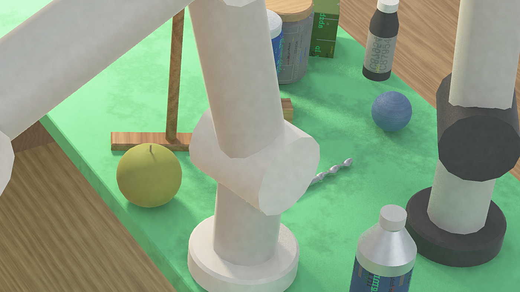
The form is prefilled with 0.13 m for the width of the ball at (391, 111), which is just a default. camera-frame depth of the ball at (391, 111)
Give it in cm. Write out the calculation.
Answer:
True size: about 5.6 cm
Edge pixels: (377, 96), (406, 125)
Size in the image = sqrt((406 - 377)^2 + (125 - 96)^2) = 41 px
Focal length: about 1400 px
Distance from the camera = focal length * true size / size in the image = 1400 * 5.6 / 41 = 191.2 cm
